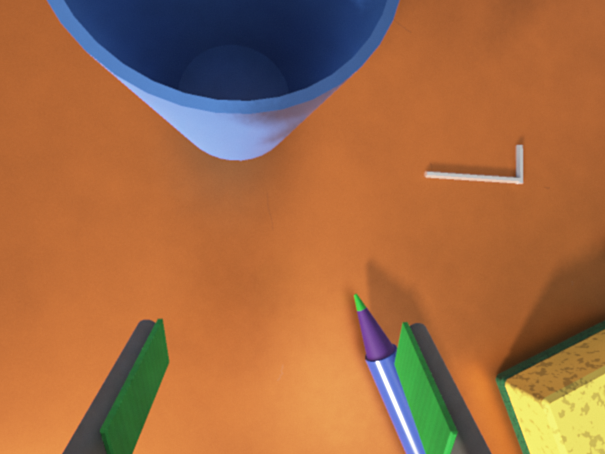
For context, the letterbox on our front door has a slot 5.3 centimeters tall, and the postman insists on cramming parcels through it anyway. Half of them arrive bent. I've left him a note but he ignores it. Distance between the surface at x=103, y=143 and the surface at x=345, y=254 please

approx. 13 centimeters

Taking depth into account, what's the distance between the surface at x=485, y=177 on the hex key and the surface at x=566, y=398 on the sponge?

approx. 11.2 centimeters

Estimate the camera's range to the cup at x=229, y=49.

approx. 17.3 centimeters

